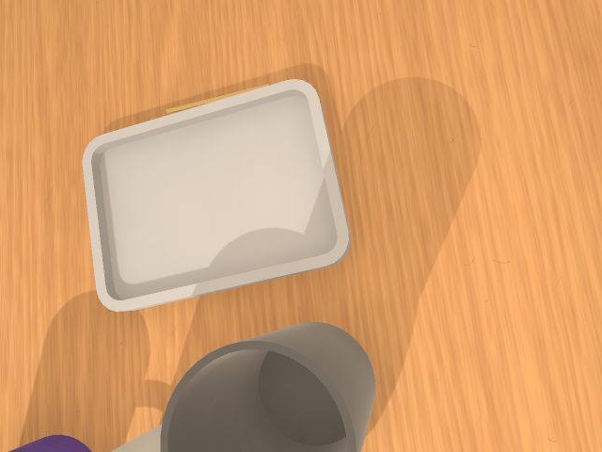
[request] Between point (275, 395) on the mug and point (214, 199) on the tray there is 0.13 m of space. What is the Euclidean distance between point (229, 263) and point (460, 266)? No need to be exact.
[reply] Approx. 0.14 m
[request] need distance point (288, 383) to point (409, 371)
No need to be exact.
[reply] Approx. 0.07 m
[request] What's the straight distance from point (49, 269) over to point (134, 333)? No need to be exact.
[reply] Approx. 0.08 m
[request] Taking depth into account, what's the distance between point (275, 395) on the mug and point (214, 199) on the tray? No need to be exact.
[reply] 0.13 m
